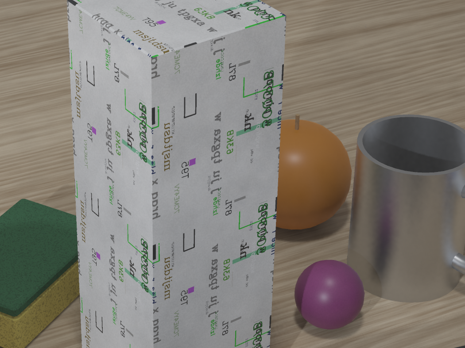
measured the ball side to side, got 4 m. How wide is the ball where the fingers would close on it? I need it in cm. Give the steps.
4 m can't be right, so I'll go by the picture.
Distance ≈ 77.7 cm
Endpoints: (294, 294), (364, 294)
Size in the image = 364 - 294 = 70 px
Focal length ≈ 1370 px
True size = distance × size in the image / focal length = 77.7 × 70 / 1370 = 4.0 cm
